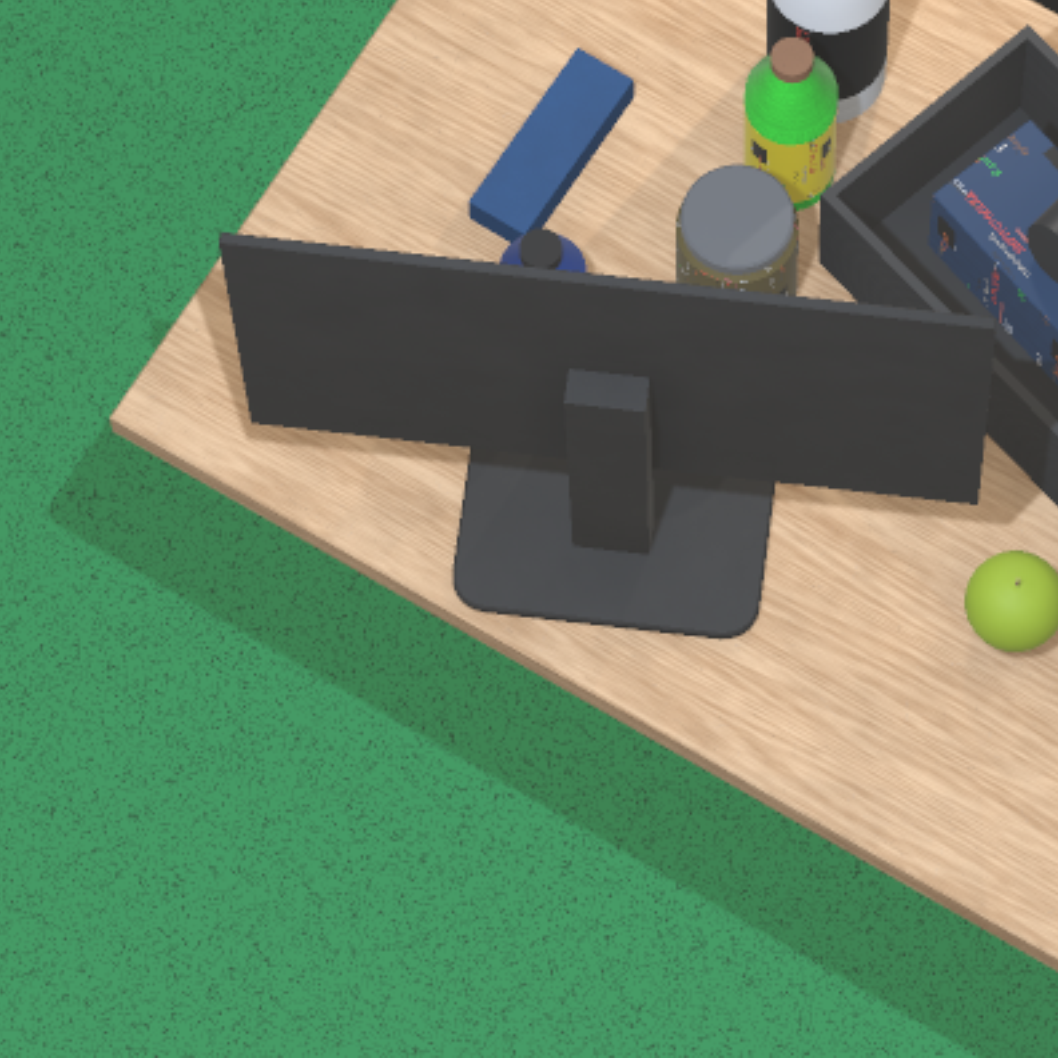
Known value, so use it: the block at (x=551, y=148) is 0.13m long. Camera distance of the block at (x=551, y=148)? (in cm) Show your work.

Real size = 13.0 cm (as stated)
Opposite edges: (493, 231), (609, 67)
Apparent size = sqrt((609 - 493)^2 + (231 - 67)^2) = 201 px
Focal length: about 6390 px
Distance = focal length * real size / apparent size = 6390 * 13.0 / 201 = 413.3 cm
